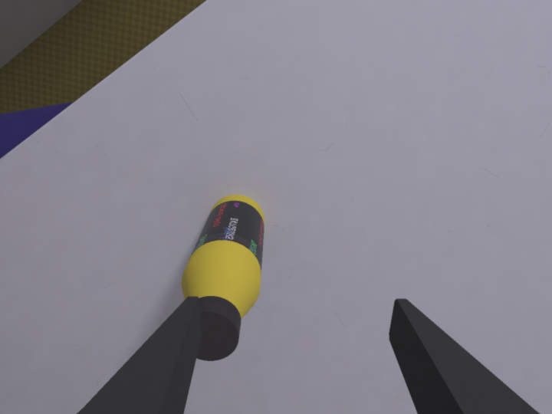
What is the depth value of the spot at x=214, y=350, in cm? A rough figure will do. 18 cm.
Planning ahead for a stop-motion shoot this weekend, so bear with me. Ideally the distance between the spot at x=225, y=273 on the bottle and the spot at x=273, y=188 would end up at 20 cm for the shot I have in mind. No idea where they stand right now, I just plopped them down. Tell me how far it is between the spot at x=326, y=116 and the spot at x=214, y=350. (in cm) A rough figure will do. 19 cm.
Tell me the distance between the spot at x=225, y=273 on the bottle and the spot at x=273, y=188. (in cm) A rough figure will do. 12 cm.
